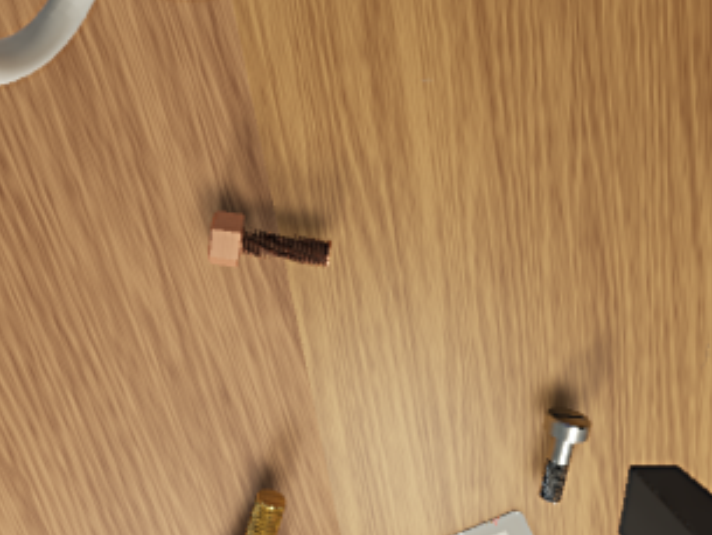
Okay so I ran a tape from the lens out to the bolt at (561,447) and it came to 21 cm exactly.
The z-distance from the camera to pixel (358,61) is 18.2 cm.
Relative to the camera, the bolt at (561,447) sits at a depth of 21 cm.
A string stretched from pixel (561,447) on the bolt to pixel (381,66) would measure 12.6 cm.
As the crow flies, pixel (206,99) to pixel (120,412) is 10.3 cm.
